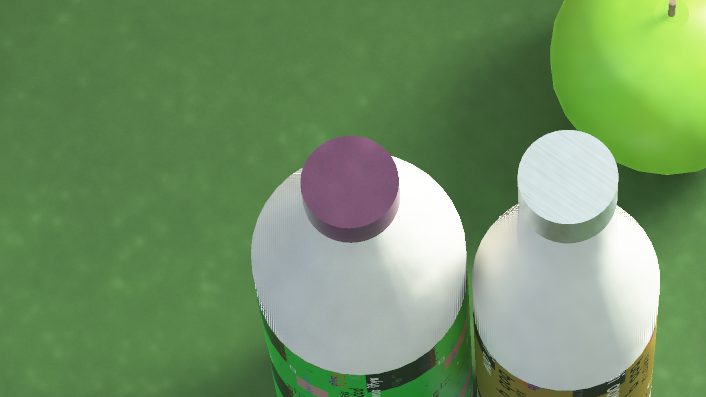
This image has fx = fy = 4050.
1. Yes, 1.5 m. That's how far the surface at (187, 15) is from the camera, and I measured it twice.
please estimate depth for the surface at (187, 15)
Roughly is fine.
1.5 m
